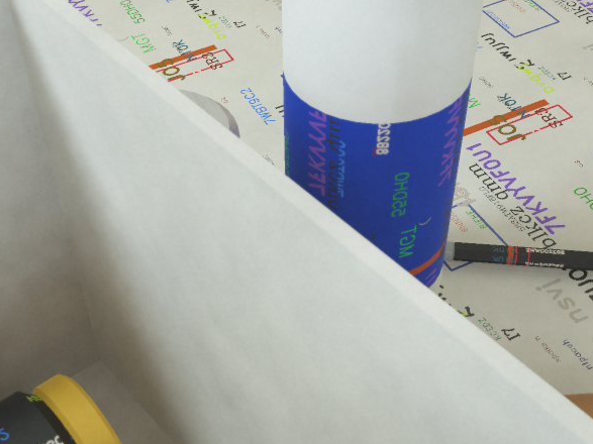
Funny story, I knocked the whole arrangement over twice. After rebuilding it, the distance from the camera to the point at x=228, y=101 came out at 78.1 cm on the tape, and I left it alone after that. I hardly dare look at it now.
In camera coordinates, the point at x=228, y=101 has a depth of 78.1 cm.
